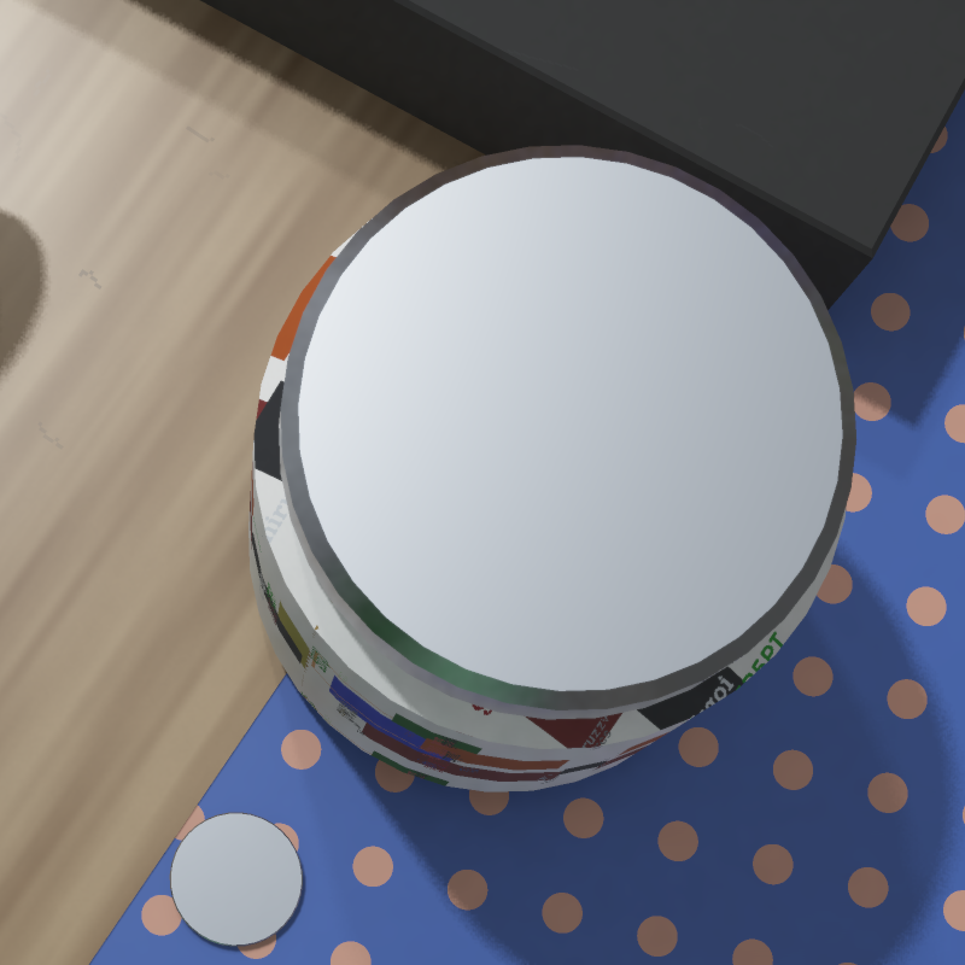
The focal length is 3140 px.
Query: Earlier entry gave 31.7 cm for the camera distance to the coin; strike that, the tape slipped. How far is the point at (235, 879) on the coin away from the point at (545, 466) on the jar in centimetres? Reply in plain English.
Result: 11.2 cm
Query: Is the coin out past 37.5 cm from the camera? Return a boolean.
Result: True
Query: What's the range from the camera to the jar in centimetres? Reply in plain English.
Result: Depth: 35.8 cm.
